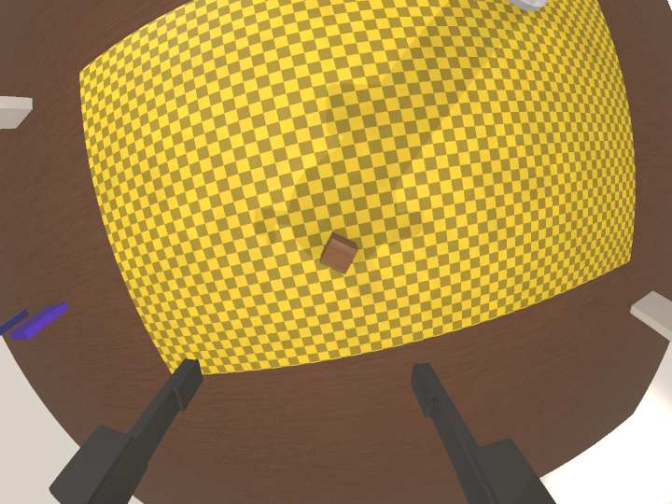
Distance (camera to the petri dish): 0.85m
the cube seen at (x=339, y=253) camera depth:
0.28m
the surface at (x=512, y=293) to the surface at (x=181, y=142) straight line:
0.46m
